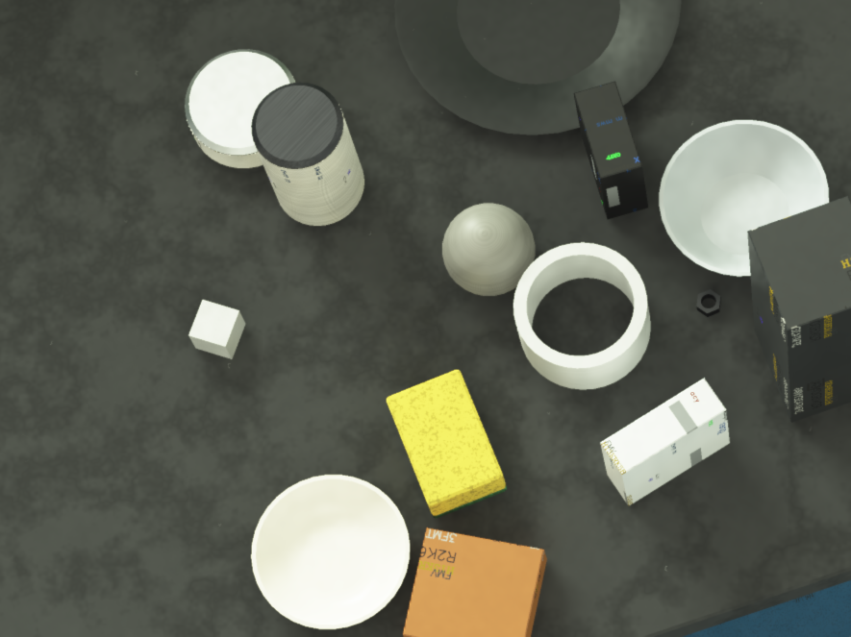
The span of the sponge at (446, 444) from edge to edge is 0.06 m.
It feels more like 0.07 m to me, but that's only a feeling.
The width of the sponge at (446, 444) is 0.06 m.
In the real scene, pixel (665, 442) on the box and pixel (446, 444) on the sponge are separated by 0.16 m, point to point.
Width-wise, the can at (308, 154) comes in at 0.06 m.
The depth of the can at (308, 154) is 2.37 m.
